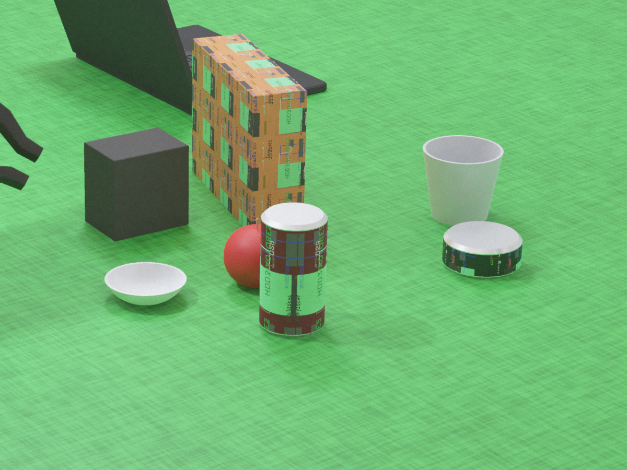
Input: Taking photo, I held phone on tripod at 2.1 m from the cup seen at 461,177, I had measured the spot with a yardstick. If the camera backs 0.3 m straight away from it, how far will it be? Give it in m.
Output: 2.4
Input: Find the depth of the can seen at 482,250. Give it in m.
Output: 2
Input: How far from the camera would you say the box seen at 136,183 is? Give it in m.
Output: 2.06
